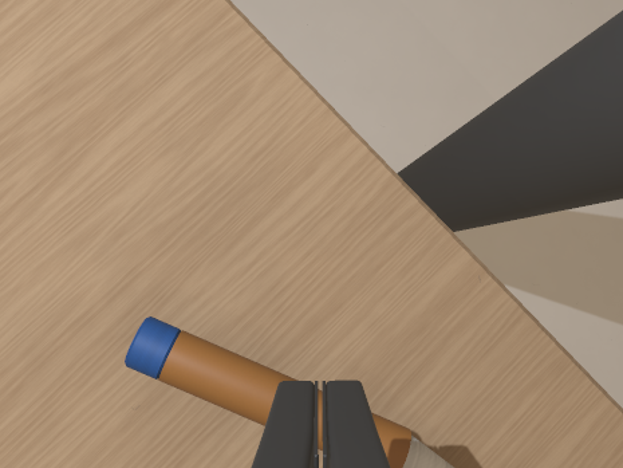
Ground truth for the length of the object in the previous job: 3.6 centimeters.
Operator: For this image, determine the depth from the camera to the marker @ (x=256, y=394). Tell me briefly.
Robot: Maybe 22.6 centimeters.
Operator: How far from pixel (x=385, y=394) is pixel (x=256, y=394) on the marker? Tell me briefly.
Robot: Straight line: 5.1 centimeters.
